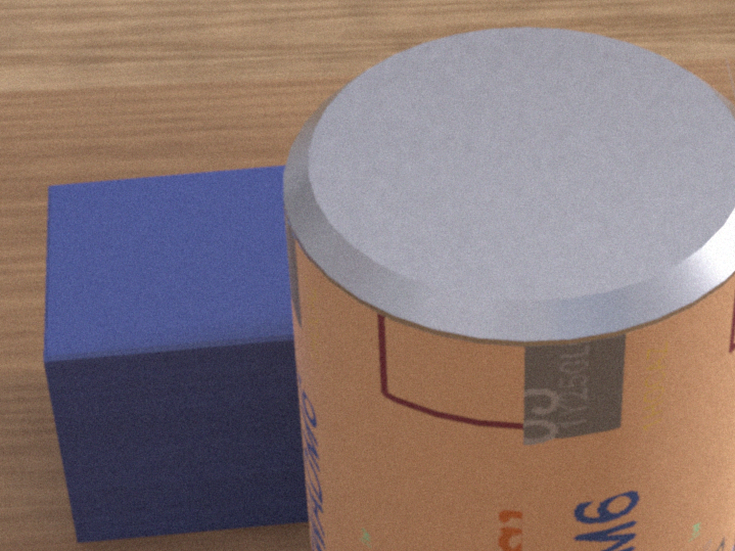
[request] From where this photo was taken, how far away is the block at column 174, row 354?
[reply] 391 mm
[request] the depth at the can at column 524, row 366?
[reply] 310 mm
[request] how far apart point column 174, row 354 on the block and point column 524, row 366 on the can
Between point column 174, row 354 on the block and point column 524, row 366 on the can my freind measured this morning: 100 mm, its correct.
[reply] 100 mm
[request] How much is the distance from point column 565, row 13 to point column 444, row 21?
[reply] 96 mm
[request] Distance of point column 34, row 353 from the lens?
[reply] 466 mm
